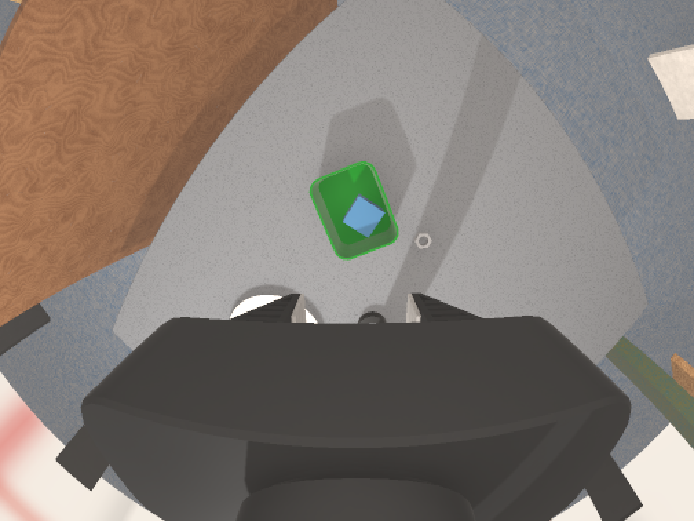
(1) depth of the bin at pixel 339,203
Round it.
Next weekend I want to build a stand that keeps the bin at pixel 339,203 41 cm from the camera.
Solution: roughly 50 cm
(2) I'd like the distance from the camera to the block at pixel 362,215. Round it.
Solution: roughly 46 cm
